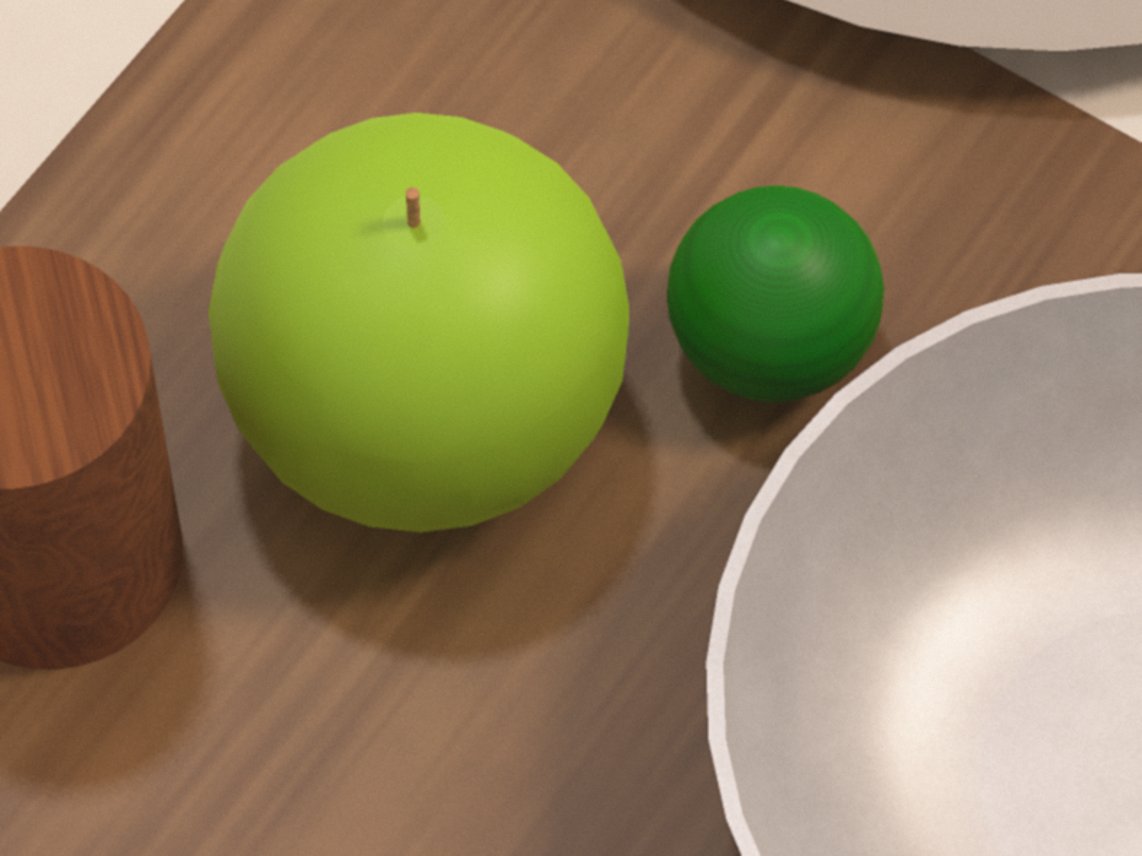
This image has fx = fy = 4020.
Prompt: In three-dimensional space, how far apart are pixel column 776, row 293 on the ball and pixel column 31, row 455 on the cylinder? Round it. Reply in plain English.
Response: A straight line from pixel column 776, row 293 on the ball to pixel column 31, row 455 on the cylinder would be 15 centimetres long.

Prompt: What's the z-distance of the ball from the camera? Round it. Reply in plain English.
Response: The ball is at a depth of 77 centimetres.

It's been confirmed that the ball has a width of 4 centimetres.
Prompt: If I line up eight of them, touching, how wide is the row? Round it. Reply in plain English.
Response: Going by the figure you gave, it's 32 centimetres.

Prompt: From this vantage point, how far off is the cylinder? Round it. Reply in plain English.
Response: The cylinder has a depth from the camera of 68 centimetres.

